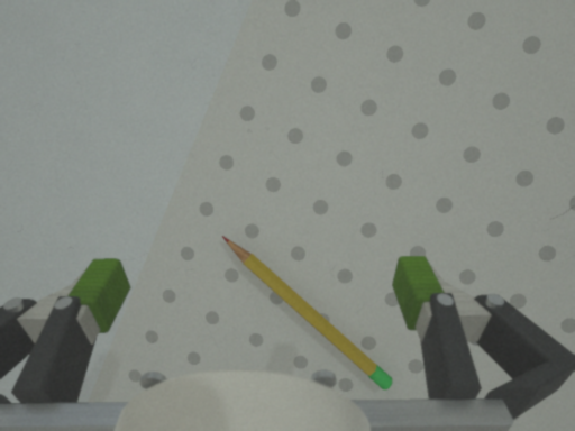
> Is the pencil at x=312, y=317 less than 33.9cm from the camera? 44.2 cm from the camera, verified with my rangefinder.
Nope.
